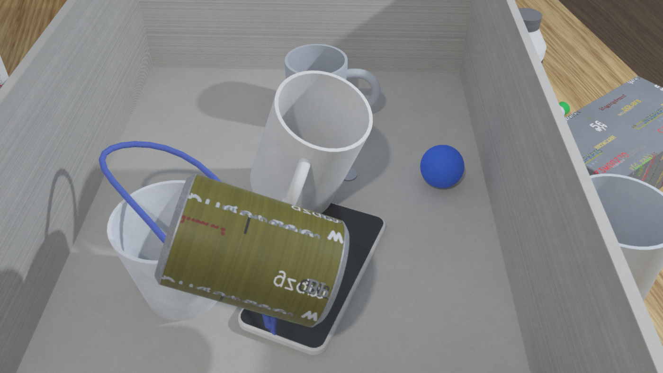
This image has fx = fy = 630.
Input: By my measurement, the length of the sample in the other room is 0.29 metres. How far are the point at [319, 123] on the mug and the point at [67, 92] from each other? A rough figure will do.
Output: Looks like 0.22 metres.
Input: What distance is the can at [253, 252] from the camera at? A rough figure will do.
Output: 0.38 metres.
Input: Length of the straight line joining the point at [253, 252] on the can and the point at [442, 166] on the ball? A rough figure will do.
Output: 0.27 metres or so.
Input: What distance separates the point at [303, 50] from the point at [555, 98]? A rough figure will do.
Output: It comes to 0.31 metres.
